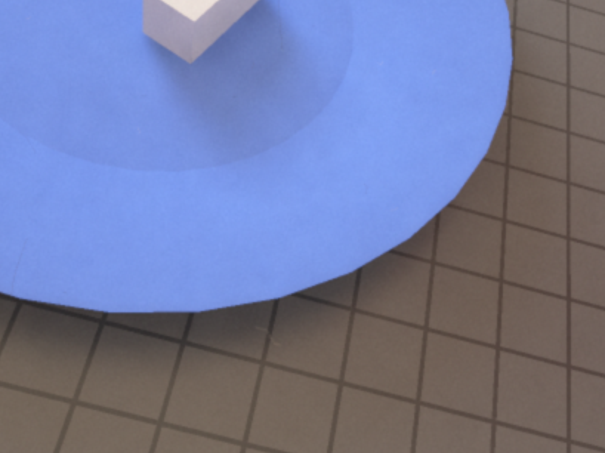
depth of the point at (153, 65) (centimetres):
24.1
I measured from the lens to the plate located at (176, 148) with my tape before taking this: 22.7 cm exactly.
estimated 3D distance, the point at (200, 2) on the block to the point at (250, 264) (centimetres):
9.6
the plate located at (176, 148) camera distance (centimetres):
22.7
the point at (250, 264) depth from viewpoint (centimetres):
19.7
